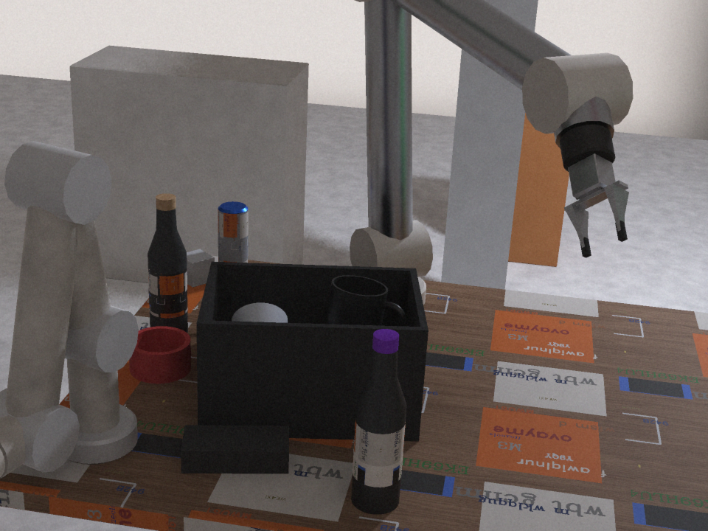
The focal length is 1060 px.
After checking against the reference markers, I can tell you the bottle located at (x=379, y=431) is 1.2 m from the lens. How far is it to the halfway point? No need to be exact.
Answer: 0.6 m.
